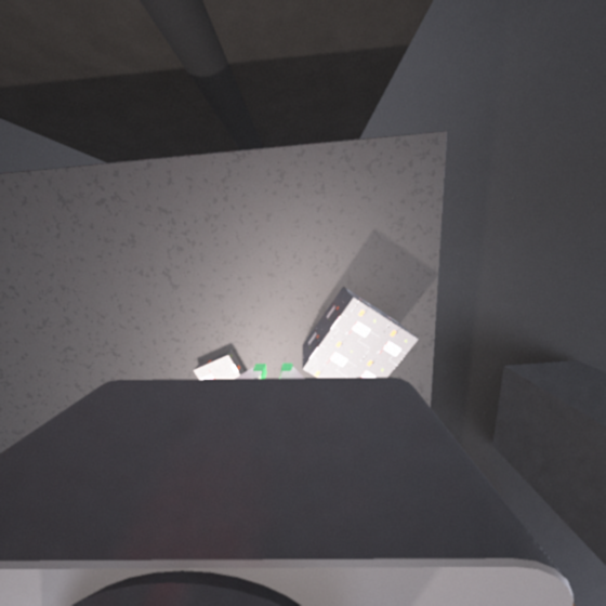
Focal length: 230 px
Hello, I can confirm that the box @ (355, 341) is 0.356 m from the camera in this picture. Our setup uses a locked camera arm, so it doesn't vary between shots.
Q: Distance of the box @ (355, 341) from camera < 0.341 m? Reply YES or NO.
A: NO
